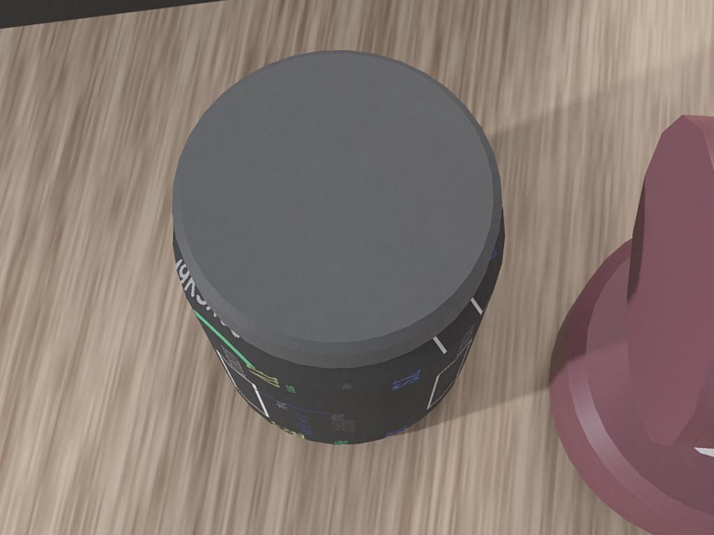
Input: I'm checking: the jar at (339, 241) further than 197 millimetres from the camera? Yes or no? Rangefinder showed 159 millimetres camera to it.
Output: no
